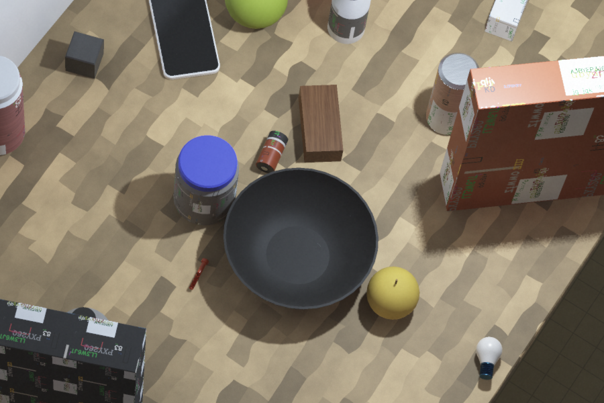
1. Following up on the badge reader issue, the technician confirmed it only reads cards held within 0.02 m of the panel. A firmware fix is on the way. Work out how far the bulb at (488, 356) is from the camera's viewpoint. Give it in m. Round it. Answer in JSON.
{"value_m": 3}
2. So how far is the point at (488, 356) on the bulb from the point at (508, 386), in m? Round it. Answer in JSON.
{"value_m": 0.9}
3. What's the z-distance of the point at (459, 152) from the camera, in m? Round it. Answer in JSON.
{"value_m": 3}
